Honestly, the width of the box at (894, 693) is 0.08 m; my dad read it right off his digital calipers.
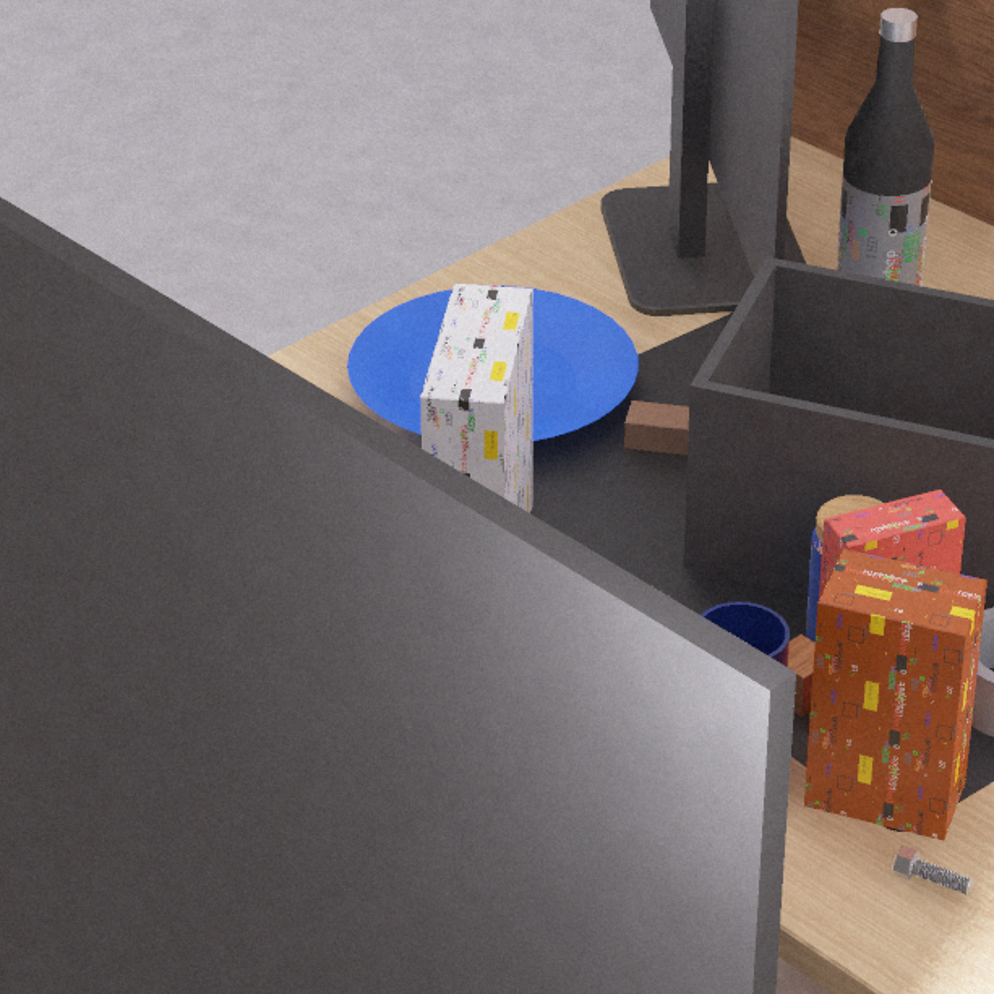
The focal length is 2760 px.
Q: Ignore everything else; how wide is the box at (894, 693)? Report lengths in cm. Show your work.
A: Physical size ~ 8.0 cm (your figure)
Answer: 8.0 cm
